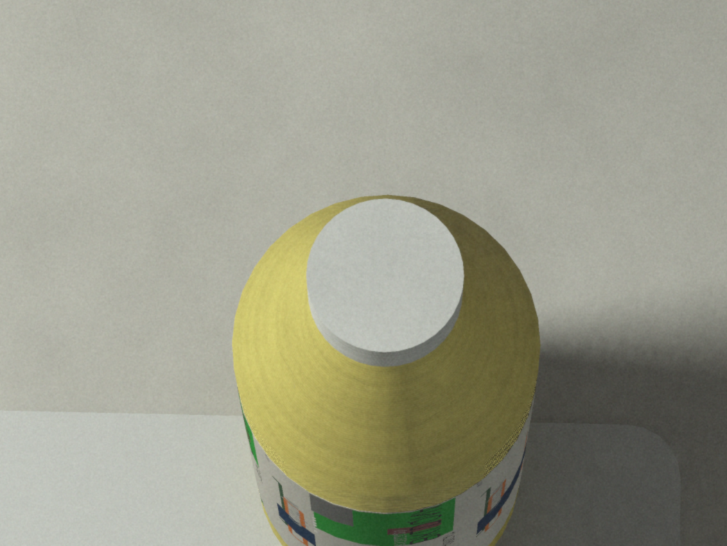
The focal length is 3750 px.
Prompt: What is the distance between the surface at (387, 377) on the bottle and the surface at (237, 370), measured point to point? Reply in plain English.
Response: Somewhere around 1.8 inches.

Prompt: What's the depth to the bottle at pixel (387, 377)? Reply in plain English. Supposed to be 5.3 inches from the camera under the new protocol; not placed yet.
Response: Roughly 28.9 inches from the viewpoint.

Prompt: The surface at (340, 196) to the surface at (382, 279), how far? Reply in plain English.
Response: Around 8.2 inches, point to point.

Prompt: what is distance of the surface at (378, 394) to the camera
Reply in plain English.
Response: It's about 29 inches away.

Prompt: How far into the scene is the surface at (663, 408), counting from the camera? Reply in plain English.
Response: It's roughly 35.7 inches from the lens.

